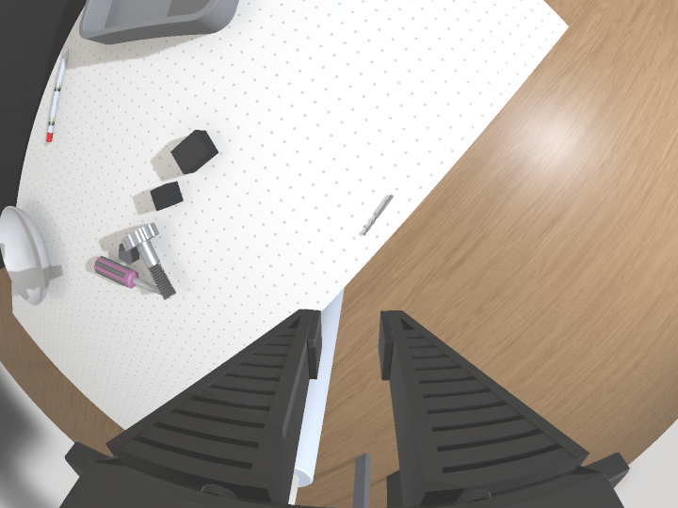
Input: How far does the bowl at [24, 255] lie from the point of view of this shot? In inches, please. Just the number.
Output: 14.8
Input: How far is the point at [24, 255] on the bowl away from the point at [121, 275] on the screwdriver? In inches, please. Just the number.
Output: 13.1
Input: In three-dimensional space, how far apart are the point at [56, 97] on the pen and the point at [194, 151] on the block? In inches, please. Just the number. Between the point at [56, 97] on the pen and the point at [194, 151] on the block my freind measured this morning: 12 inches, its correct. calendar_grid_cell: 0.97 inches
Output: 12
